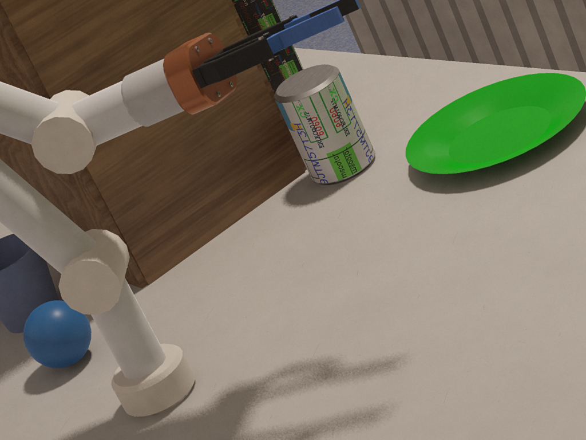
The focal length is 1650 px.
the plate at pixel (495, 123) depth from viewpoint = 1.71 meters.
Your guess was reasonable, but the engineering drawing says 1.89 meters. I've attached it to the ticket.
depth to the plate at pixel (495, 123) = 1.89 meters.
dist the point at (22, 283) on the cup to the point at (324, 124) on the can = 0.39 meters.
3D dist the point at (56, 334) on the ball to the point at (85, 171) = 0.19 meters.
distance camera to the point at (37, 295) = 1.92 meters.
